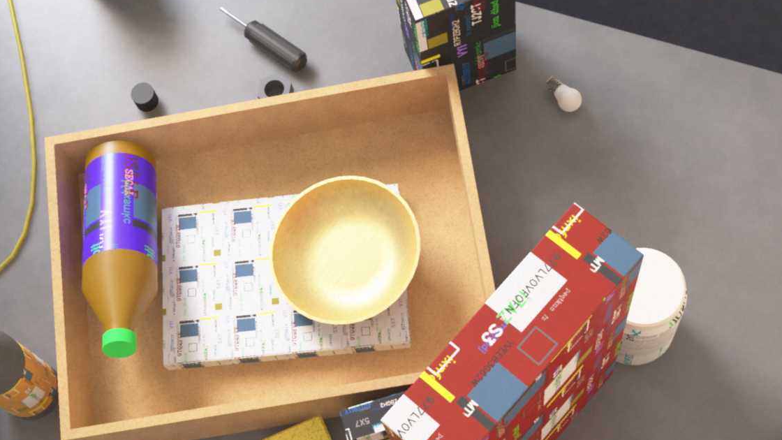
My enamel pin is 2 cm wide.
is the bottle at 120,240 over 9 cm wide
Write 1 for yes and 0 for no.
0
